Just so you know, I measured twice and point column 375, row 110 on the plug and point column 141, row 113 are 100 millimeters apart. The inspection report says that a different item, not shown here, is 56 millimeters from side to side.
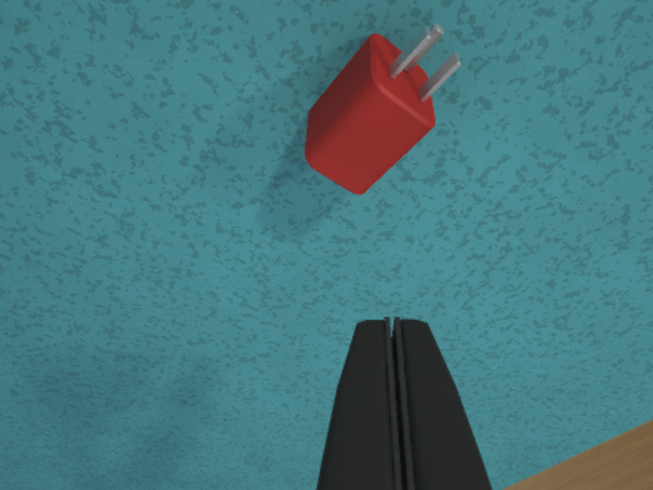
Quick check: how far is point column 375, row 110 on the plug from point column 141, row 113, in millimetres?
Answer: It's 100 millimeters.
